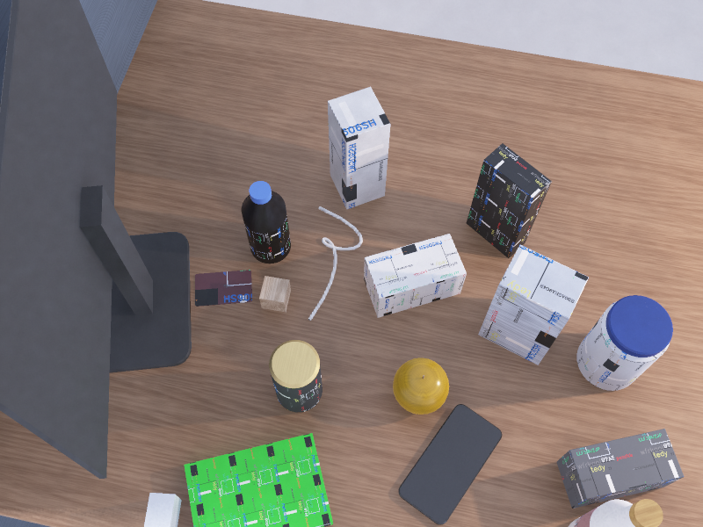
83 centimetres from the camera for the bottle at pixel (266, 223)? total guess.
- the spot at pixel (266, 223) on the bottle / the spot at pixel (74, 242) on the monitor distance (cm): 28.9
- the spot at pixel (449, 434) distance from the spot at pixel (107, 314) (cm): 48.7
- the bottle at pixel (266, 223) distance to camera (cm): 110.1
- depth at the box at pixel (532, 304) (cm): 99.4
